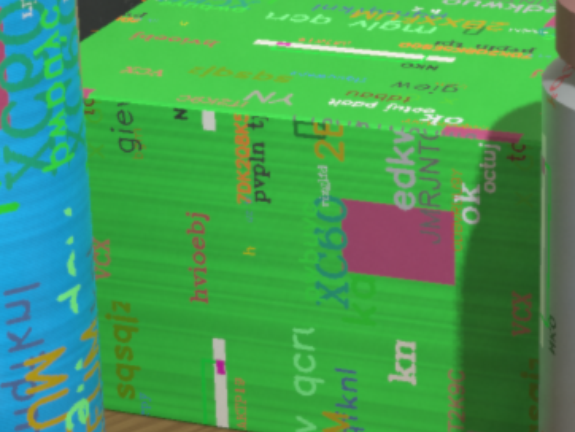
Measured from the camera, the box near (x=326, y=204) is 0.52 m away.
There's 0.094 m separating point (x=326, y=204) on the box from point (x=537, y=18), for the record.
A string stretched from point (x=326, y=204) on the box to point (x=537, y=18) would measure 0.094 m.
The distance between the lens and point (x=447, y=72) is 0.543 m.
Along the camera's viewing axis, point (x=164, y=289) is 0.547 m out.
